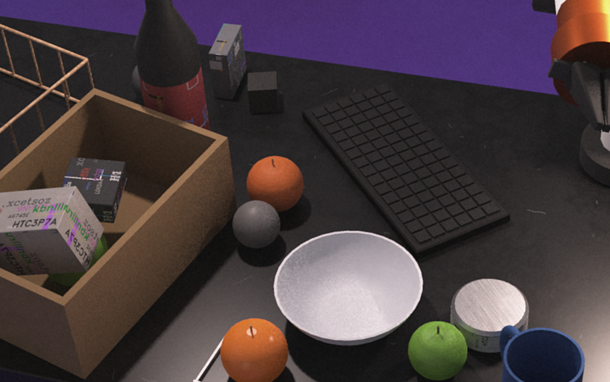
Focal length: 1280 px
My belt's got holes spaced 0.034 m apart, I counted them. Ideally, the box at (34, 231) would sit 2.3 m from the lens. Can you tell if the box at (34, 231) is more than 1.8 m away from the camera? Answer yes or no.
No
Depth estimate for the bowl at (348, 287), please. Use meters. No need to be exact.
1.5
